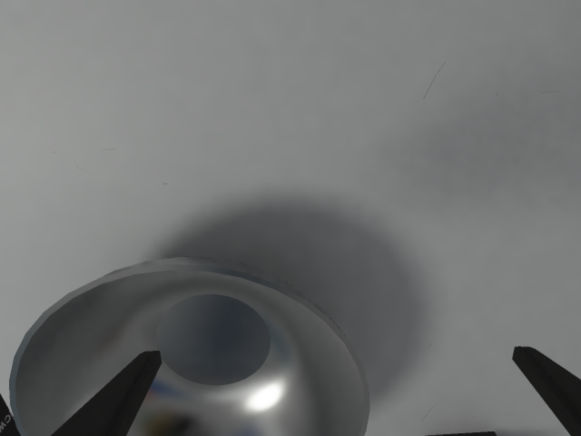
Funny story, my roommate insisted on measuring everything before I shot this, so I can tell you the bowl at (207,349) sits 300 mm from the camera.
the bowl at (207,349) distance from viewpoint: 300 mm
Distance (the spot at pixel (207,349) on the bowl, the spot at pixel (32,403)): 113 mm
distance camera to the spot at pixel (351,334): 304 mm
